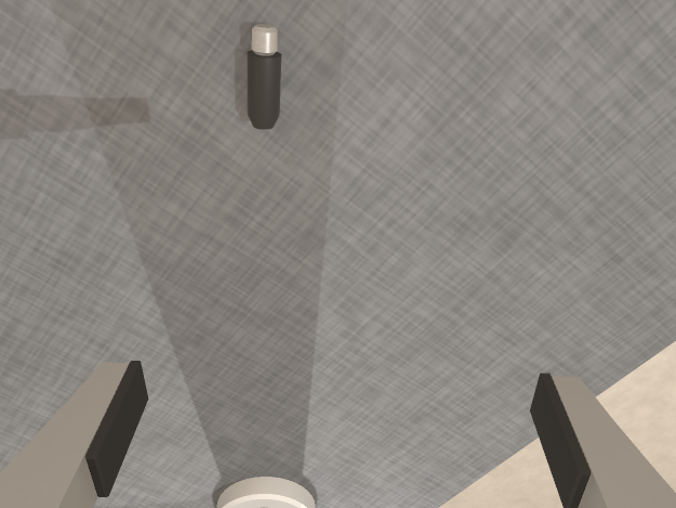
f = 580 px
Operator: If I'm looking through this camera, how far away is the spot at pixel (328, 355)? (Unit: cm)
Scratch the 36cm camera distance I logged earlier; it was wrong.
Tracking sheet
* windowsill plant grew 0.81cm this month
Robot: approximately 43.4cm
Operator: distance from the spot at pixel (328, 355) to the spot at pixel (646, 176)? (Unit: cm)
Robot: approximately 24.8cm
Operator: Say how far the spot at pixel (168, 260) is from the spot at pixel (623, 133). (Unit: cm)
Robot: approximately 29.8cm
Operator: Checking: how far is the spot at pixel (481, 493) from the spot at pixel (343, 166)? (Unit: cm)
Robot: approximately 187.2cm
